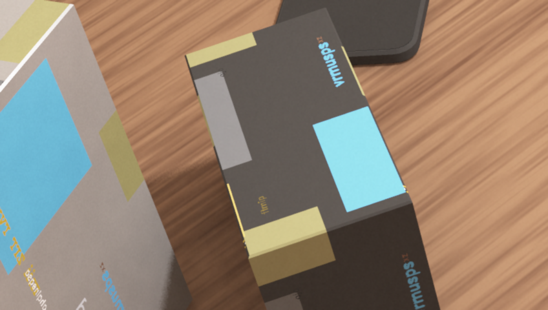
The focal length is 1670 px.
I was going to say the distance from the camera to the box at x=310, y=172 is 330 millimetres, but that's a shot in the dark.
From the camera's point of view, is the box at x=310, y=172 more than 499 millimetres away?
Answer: Yes
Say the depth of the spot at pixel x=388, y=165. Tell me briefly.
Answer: Looks like 618 millimetres.
